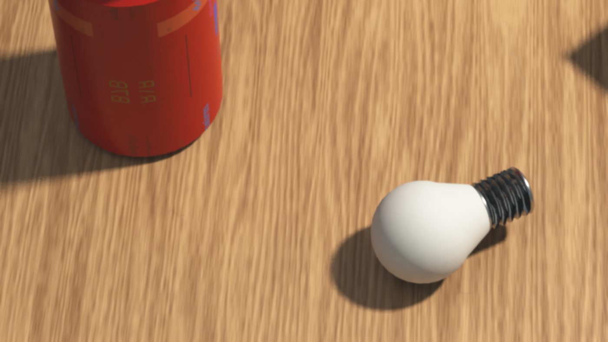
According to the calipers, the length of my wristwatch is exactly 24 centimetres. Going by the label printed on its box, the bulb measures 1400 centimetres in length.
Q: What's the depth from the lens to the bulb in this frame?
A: That's 94.4 centimetres.
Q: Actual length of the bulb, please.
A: It looks closer to 7.7 centimetres, so I'd double-check that 1400 centimetres.
